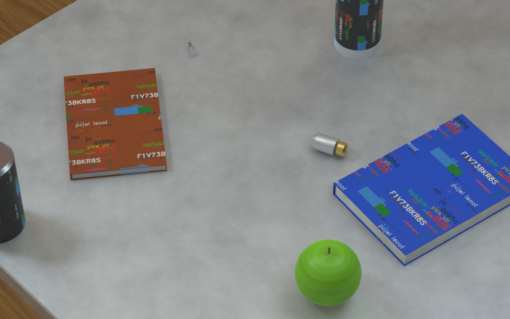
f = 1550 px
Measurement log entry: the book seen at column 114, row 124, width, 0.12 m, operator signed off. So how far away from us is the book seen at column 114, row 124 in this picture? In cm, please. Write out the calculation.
Real size ≈ 12.0 cm (as stated)
Edges: (67, 128), (161, 119)
Size in the image = √((161 - 67)² + (128 - 119)²) = 94 px
Depth = focal length · real size / size in the image = 1550 · 12.0 / 94 = 197.9 cm
